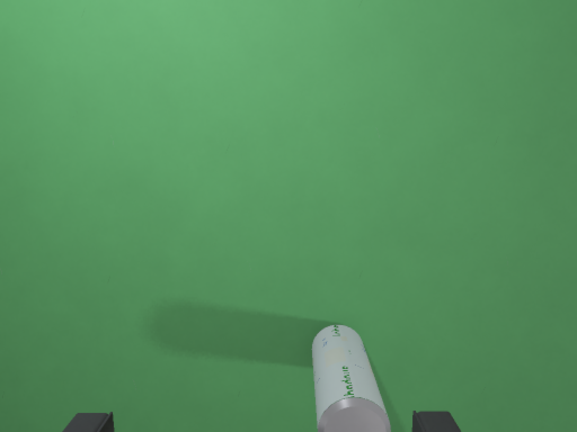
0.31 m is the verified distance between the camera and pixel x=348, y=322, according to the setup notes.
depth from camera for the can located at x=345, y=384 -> 0.228 m
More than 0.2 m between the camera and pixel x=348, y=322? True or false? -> true
